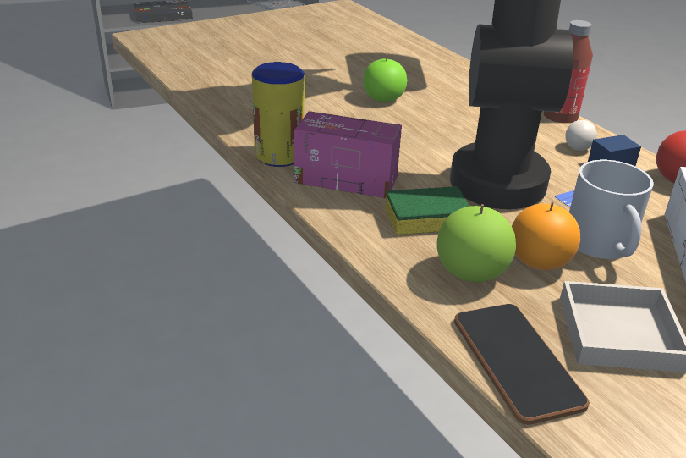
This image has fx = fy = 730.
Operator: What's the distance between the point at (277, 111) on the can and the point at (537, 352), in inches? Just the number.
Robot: 17.5
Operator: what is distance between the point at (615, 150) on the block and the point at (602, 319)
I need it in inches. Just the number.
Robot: 12.7
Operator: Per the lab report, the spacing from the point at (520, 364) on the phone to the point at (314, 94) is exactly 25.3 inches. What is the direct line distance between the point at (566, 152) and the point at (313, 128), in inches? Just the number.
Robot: 14.8
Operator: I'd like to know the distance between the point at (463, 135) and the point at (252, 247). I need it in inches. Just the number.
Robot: 36
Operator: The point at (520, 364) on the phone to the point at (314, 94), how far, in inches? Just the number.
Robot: 25.3
